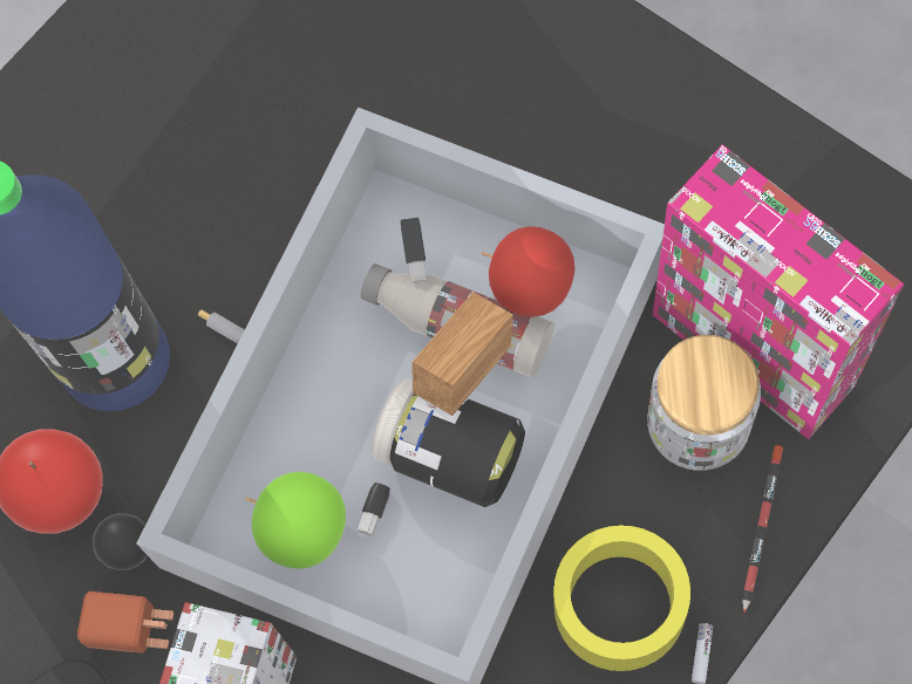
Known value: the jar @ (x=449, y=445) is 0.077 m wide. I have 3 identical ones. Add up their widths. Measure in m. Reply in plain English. That comes to 0.231 m.
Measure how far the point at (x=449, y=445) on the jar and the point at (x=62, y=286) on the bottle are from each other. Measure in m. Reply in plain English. Straight line: 0.351 m.
